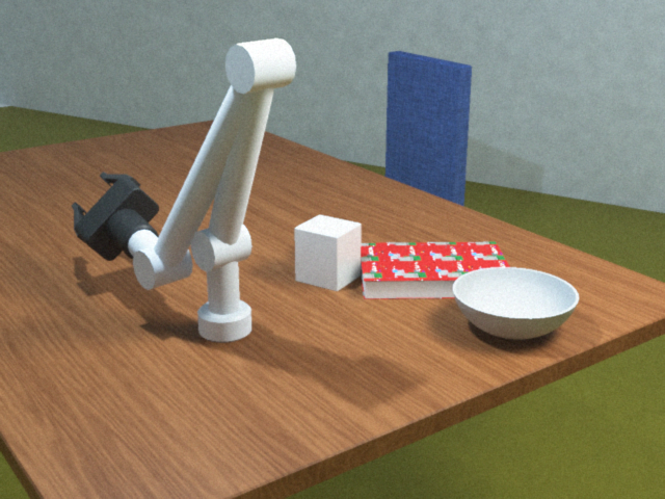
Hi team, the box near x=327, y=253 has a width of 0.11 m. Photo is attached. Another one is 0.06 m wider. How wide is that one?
0.17 m
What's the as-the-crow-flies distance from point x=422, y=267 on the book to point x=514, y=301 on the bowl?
Around 0.17 m
